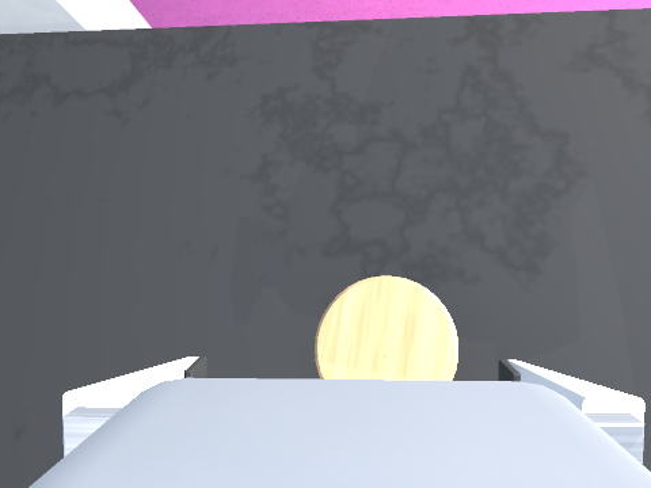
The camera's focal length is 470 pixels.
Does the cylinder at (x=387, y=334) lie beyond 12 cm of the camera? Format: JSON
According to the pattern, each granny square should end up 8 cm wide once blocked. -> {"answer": true}
